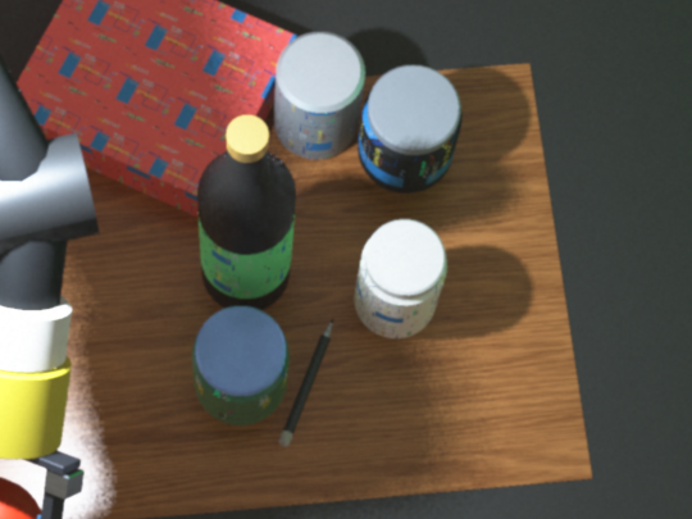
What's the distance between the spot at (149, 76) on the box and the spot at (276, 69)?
0.11 metres
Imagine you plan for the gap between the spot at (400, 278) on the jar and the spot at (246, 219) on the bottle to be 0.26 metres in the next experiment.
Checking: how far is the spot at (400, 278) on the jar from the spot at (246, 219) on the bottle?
0.15 metres
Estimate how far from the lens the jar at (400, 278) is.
1.52 metres
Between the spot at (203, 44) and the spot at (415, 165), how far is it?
0.22 metres
